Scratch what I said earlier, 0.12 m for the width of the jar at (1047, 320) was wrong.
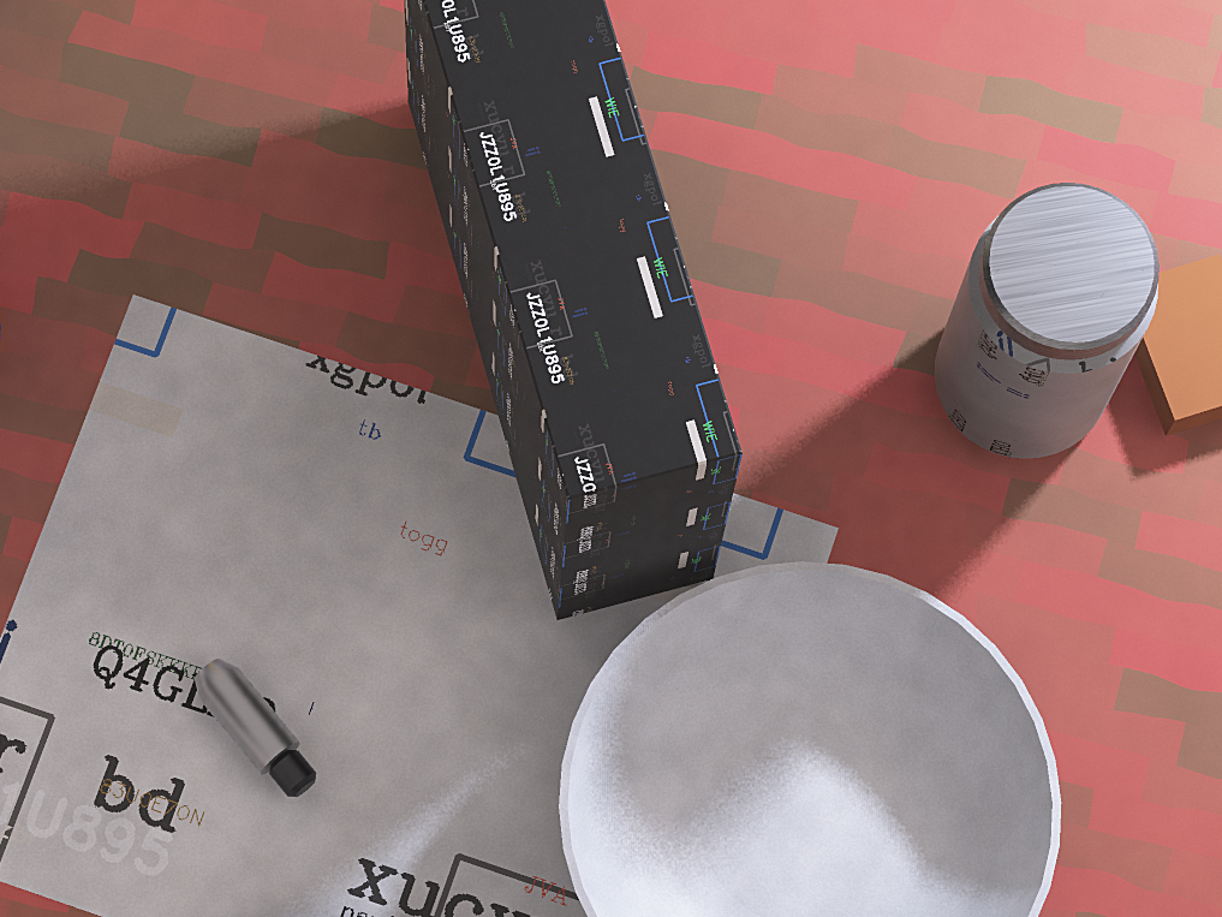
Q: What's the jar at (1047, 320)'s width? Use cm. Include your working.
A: Depth ~ 135.0 cm
Endpoints: (963, 279), (1129, 361)
Apparent size = sqrt((1129 - 963)**2 + (361 - 279)**2) = 185 px
Focal length ~ 4030 px
True size = depth * apparent size / focal length = 135.0 * 185 / 4030 = 6.2 cm
